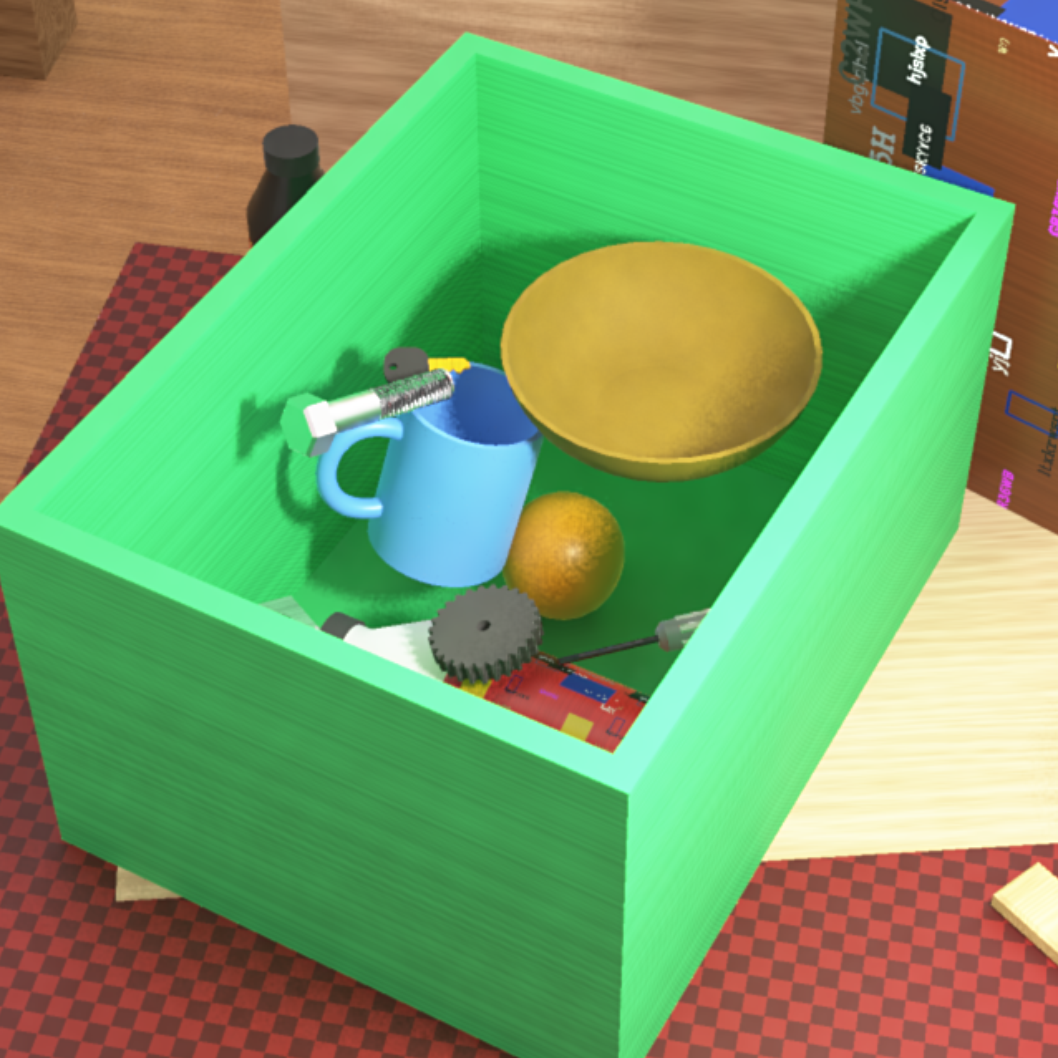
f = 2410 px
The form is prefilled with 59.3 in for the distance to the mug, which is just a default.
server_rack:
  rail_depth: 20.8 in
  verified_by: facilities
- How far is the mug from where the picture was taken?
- roughly 45.3 in
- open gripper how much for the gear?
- roughly 2 in
